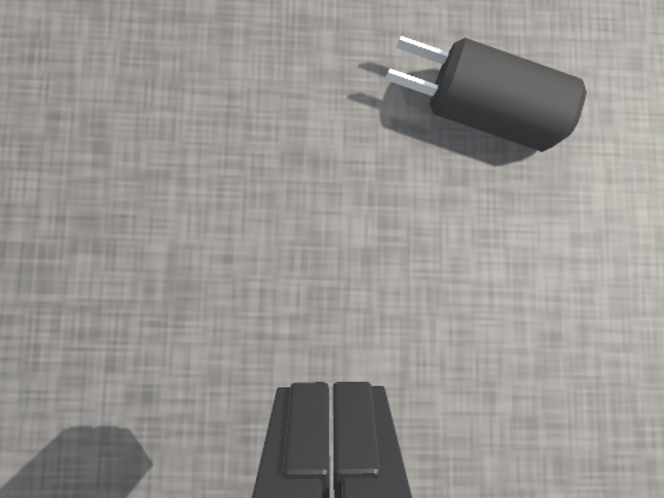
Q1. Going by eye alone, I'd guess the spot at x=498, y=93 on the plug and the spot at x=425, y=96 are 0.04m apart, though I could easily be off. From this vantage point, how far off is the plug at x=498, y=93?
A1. ~0.188m

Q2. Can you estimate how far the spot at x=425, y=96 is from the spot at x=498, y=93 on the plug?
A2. ~0.034m

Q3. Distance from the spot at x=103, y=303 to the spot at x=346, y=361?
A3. ~0.086m

